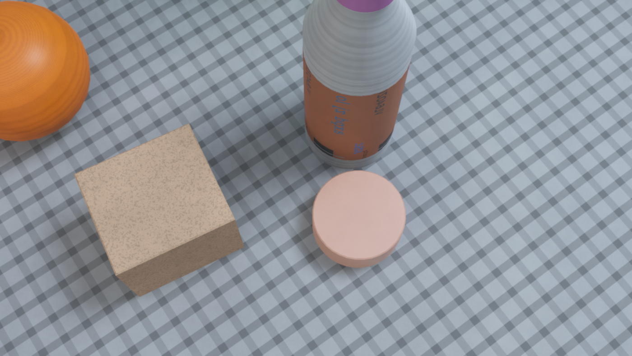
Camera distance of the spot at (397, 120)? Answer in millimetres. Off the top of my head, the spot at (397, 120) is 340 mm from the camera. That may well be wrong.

463 mm.

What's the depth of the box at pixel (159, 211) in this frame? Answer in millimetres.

383 mm.

